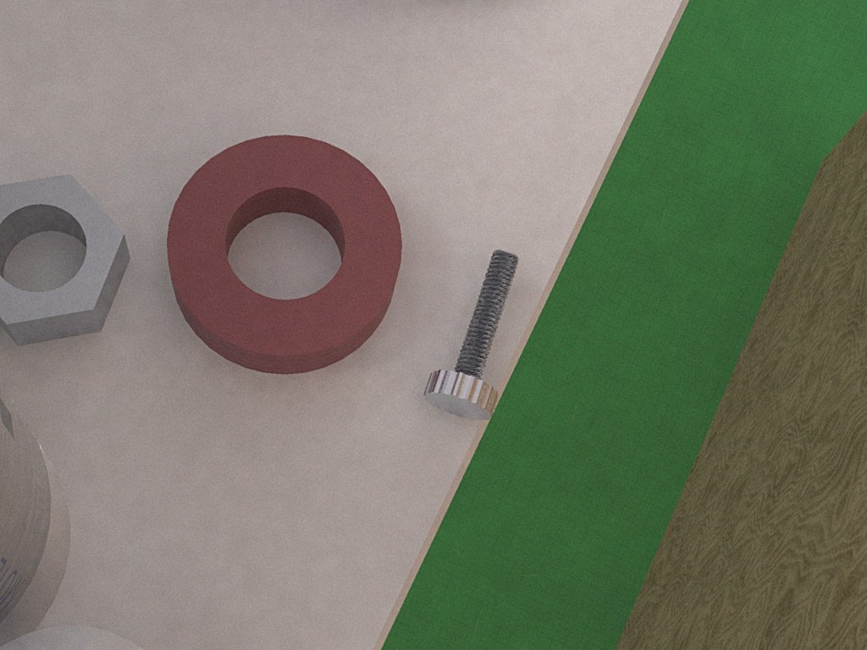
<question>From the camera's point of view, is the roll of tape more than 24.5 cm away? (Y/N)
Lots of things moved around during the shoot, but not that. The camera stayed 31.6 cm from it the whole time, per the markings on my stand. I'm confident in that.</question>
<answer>Y</answer>
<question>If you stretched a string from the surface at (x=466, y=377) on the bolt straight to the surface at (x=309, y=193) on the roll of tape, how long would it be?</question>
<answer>About 5 cm</answer>
